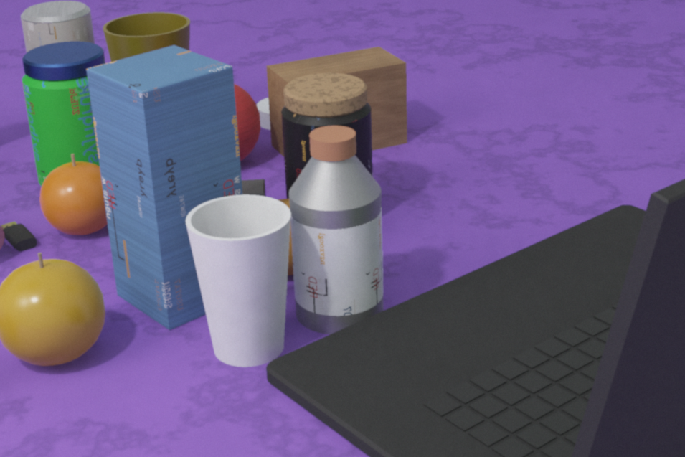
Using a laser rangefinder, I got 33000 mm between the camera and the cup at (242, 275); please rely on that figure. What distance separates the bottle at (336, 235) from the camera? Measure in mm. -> about 741 mm
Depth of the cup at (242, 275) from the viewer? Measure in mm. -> I think there's been a mix-up: it looks like 705 mm, not 33000 mm.
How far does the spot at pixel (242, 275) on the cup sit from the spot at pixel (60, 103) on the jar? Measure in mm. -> about 330 mm
